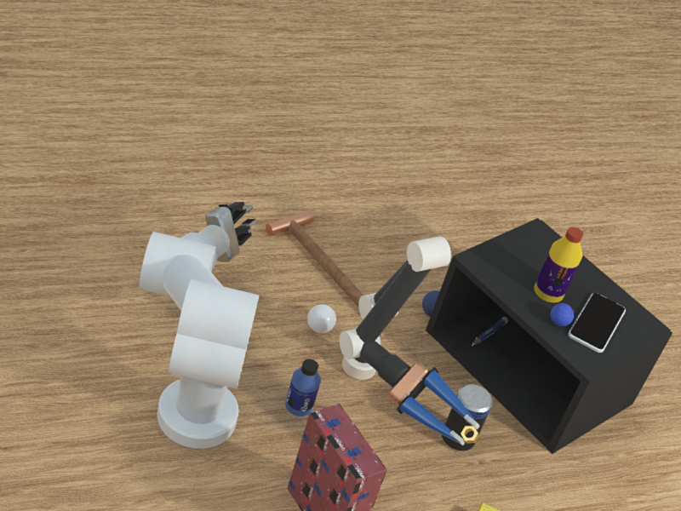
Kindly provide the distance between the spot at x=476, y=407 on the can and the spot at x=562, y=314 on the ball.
Roughly 0.24 m

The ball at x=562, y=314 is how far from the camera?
Roughly 2.26 m

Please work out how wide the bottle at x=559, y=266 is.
Roughly 0.06 m

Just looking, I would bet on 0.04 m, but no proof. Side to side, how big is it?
Roughly 0.06 m

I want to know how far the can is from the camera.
Roughly 2.21 m

